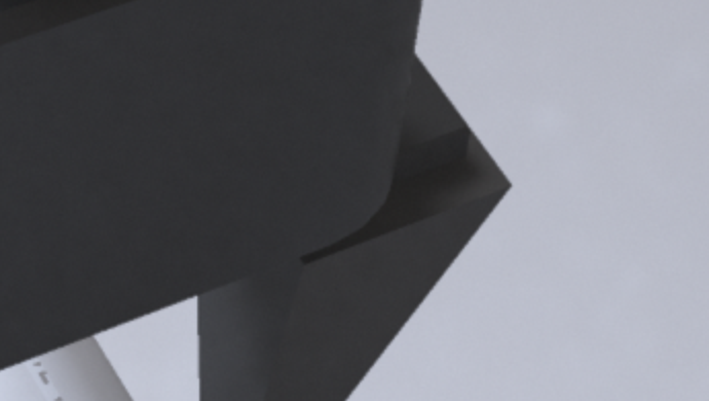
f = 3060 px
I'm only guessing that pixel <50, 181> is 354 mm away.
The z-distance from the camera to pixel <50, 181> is 329 mm.
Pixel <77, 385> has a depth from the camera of 430 mm.
